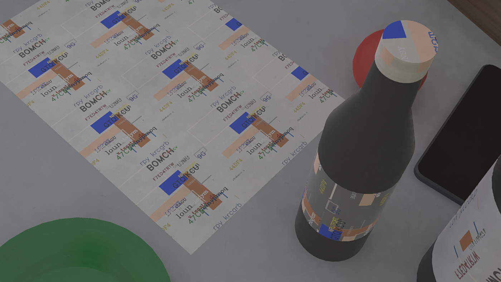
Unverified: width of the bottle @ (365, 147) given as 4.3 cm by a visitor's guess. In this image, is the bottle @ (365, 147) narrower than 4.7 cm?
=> nope
